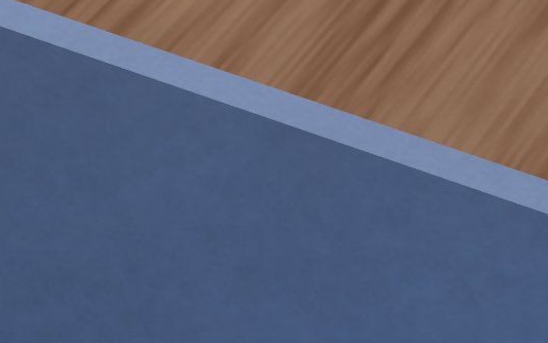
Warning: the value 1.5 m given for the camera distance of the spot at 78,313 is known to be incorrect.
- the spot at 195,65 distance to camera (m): 0.25
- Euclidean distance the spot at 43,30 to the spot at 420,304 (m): 0.05
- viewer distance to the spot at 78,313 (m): 0.28
